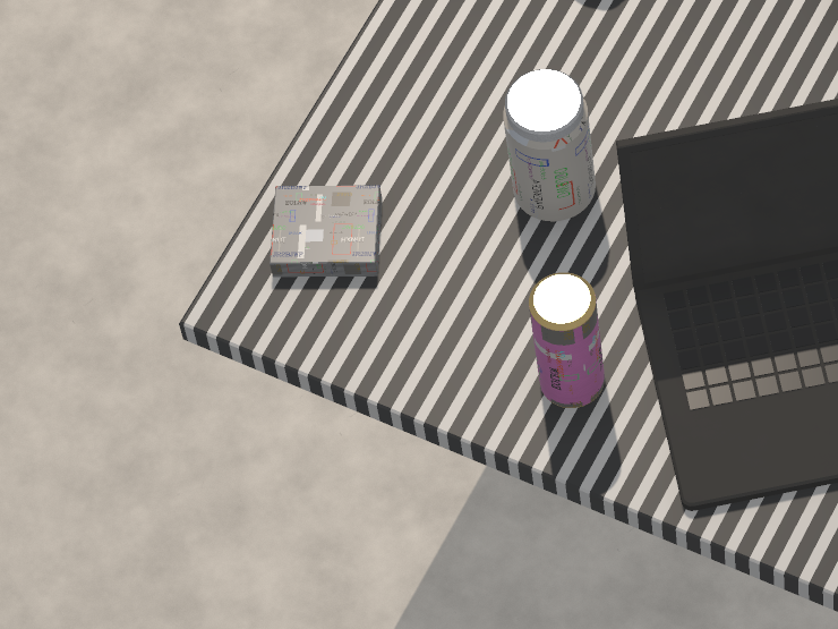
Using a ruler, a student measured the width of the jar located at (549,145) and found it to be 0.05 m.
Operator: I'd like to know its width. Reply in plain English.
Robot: Measured across, the jar located at (549,145) comes to 0.05 m.
